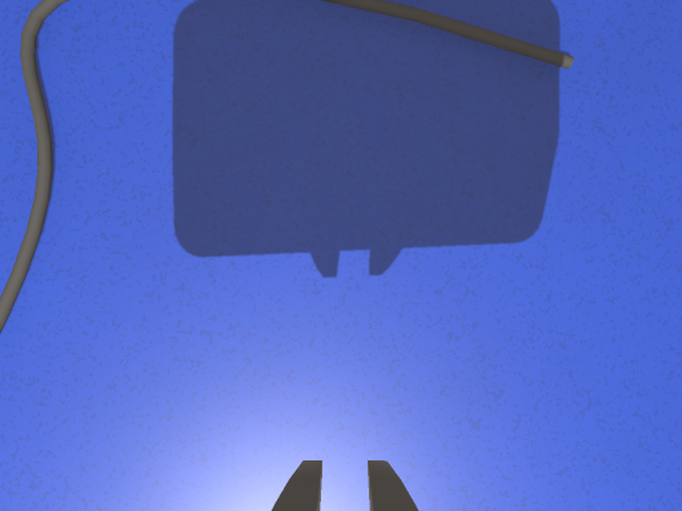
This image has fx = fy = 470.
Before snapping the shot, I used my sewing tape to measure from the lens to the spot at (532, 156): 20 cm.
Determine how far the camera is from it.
20 cm.
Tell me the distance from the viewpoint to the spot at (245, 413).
Approximately 19 cm.
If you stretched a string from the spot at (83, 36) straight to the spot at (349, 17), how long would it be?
Approximately 11 cm.
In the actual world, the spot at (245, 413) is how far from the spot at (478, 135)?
Approximately 15 cm.
